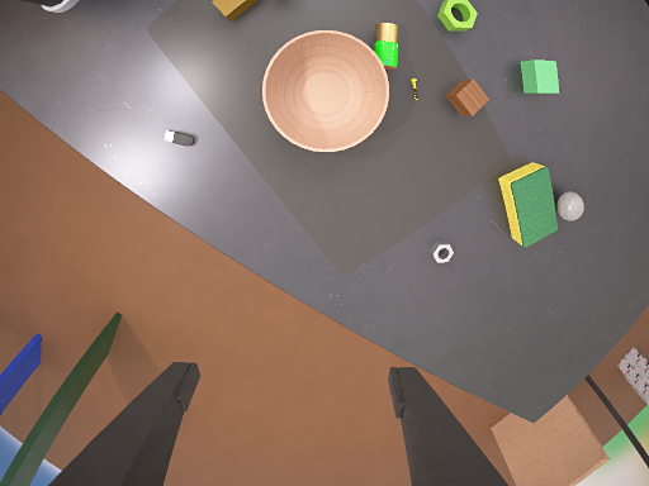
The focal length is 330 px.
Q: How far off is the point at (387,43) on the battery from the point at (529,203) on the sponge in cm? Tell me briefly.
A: approx 26 centimetres
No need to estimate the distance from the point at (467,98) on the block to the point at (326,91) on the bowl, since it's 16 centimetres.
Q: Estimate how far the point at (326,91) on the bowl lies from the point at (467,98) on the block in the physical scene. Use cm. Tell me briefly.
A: It comes to 16 centimetres.
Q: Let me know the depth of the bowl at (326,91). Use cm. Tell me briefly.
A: 34 centimetres.
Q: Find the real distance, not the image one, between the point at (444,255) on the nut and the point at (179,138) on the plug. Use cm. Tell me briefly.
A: Straight line: 37 centimetres.
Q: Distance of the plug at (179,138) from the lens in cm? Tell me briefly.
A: The camera is 35 centimetres from the plug at (179,138).
